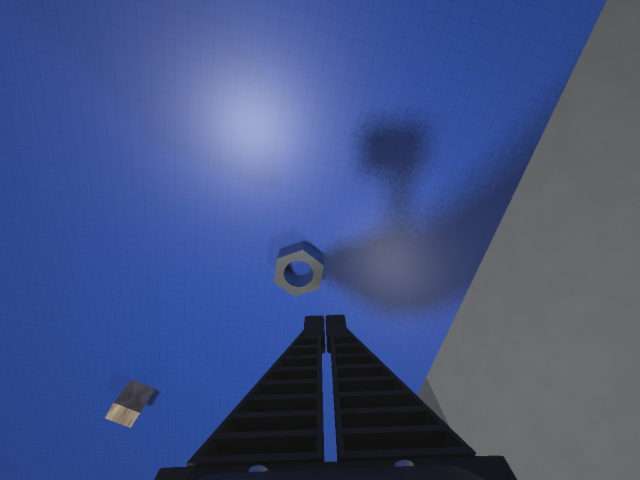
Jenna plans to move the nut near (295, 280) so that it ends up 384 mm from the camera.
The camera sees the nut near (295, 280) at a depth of 226 mm.
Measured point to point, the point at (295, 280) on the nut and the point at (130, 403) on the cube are 218 mm apart.
